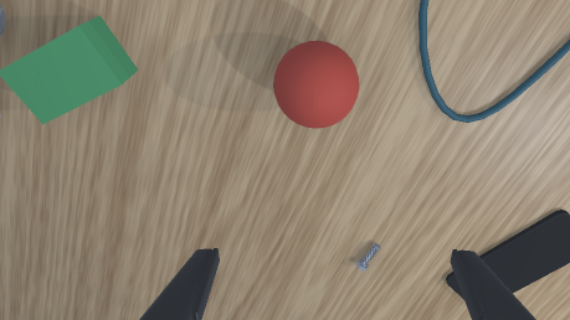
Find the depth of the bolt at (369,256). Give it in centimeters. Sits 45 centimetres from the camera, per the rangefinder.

It's 45 centimetres away.

